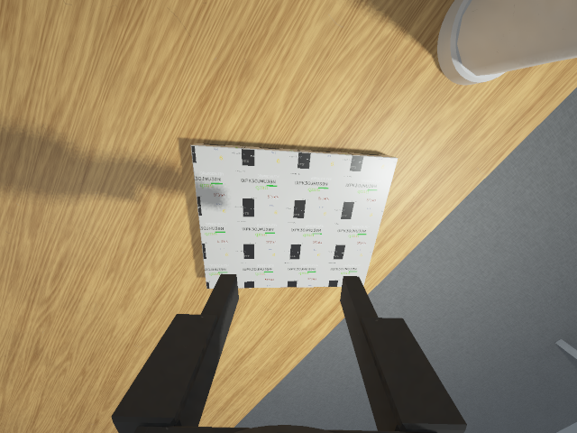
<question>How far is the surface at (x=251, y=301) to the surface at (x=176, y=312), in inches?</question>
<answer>A straight line from the surface at (x=251, y=301) to the surface at (x=176, y=312) would be 4.7 in long.</answer>
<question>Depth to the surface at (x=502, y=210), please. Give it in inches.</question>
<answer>The z-distance from the camera to the surface at (x=502, y=210) is 44 in.</answer>
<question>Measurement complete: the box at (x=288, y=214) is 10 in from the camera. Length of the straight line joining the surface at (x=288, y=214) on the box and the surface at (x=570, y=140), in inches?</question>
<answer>The straight-line distance between the surface at (x=288, y=214) on the box and the surface at (x=570, y=140) is 61.7 in.</answer>
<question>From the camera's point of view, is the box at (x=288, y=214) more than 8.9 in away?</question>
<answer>yes</answer>
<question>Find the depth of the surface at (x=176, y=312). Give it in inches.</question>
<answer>In camera coordinates, the surface at (x=176, y=312) has a depth of 13 in.</answer>
